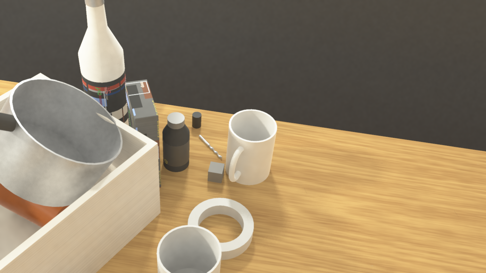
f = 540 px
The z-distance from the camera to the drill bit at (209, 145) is 41.5 in.
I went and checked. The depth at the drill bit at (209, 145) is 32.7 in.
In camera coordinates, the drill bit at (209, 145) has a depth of 32.7 in.
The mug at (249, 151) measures 2.5 in across.
